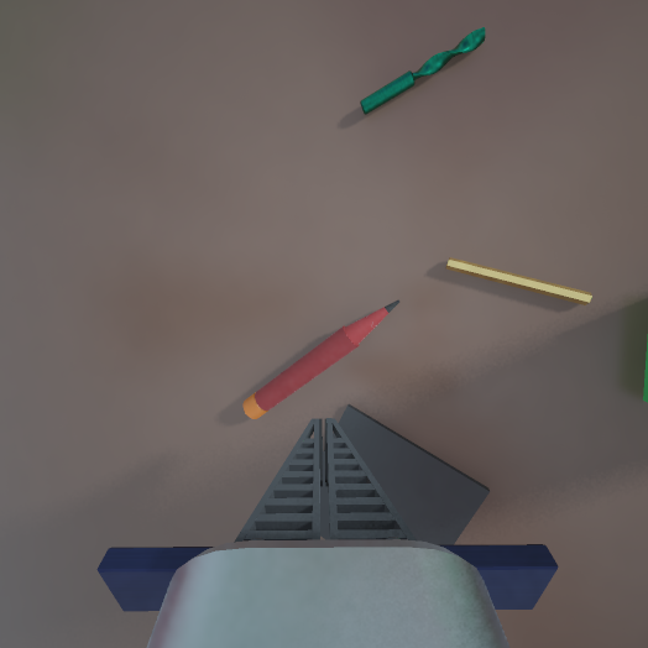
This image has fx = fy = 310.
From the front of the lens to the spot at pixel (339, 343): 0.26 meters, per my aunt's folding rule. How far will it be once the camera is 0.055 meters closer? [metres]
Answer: 0.205 meters
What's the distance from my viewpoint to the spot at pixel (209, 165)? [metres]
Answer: approximately 0.309 meters
